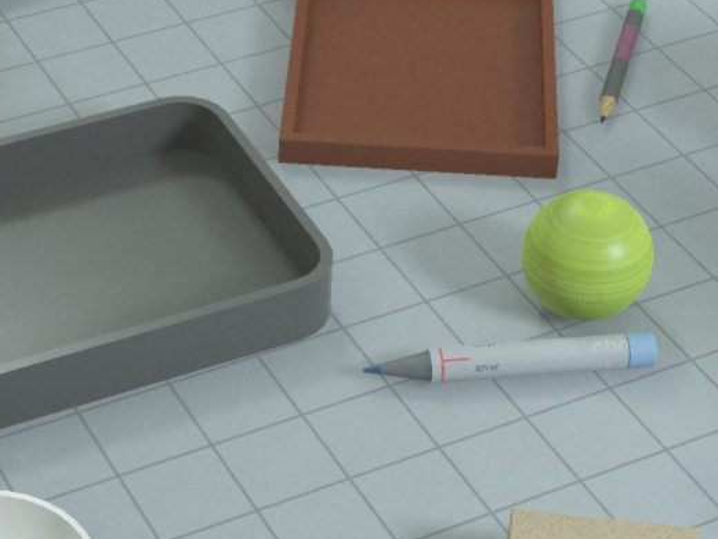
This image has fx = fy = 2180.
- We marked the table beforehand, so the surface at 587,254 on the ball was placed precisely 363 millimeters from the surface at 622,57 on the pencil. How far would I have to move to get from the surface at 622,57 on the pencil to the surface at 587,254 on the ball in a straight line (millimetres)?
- 363 millimeters
